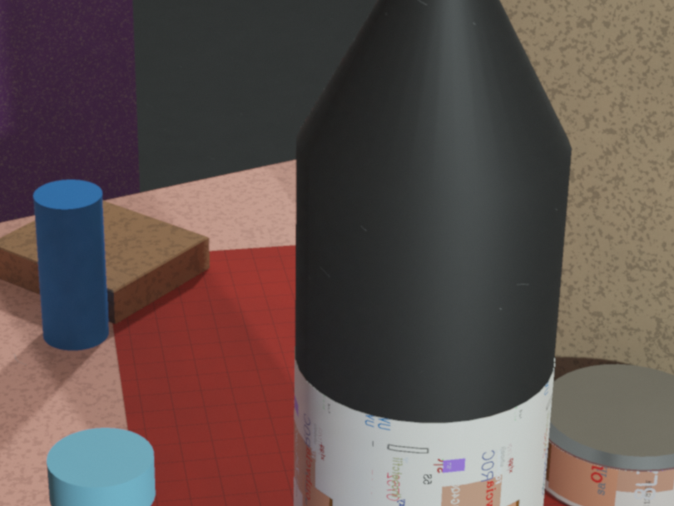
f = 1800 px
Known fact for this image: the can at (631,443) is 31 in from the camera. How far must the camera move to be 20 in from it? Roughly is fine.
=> 11 in
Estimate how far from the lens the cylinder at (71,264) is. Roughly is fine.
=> 35 in
